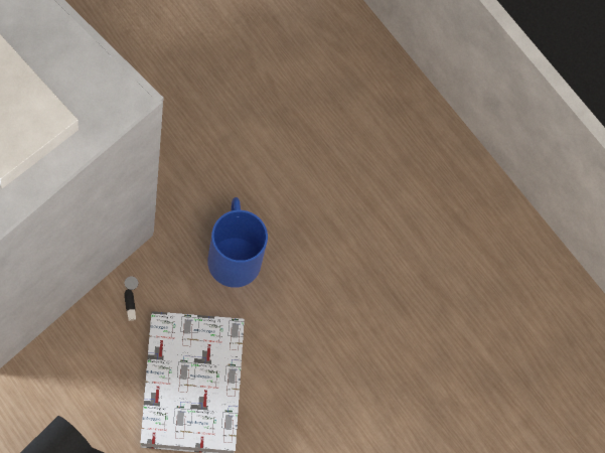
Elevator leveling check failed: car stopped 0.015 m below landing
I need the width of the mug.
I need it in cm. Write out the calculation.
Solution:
Distance from the camera ≈ 268.8 cm
Opposite edges: (211, 237), (264, 250)
Size in pixels = √((264 - 211)² + (250 - 237)²) = 55 px
Focal length ≈ 1780 px
Real size = distance from the camera × size in pixels / focal length = 268.8 × 55 / 1780 = 8.3 cm
